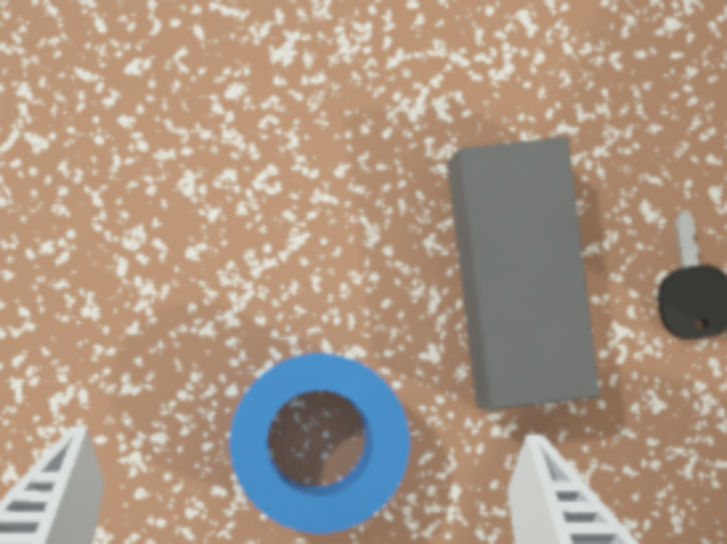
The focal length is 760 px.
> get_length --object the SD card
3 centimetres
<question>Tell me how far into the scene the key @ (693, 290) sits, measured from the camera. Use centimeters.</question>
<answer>The camera is 25.9 cm from the key @ (693, 290).</answer>
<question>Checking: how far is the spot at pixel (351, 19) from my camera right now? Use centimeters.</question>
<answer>Close to 26 cm.</answer>
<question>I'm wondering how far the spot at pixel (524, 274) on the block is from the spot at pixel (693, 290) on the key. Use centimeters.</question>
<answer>Roughly 6.3 cm in a straight line.</answer>
